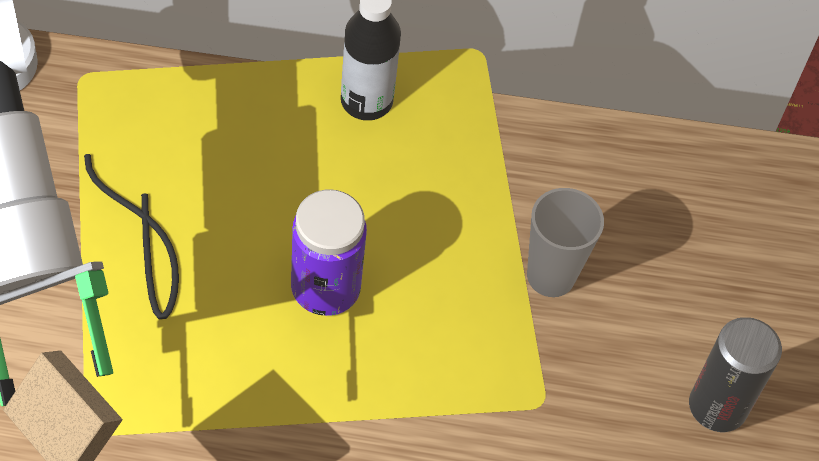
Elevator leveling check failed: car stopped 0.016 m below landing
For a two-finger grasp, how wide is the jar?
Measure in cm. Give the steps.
Depth ≈ 160.2 cm
Endpoints: (292, 249), (363, 256)
Span in the image = √((363 − 292)² + (256 − 249)²) = 71 px
Focal length ≈ 1770 px
True span = depth × span in the image ÷ focal length = 160.2 × 71 ÷ 1770 = 6.4 cm
